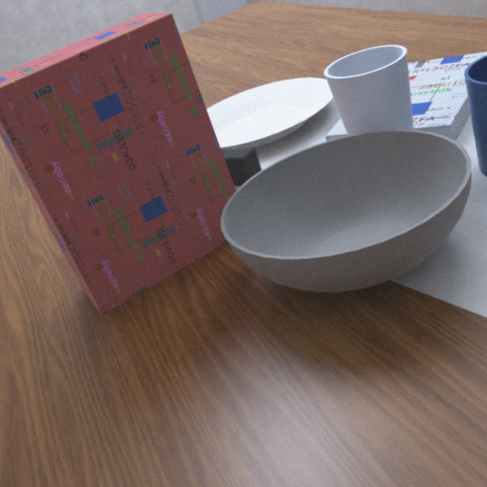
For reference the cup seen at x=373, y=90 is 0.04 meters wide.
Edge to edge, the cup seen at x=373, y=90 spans 0.04 meters.
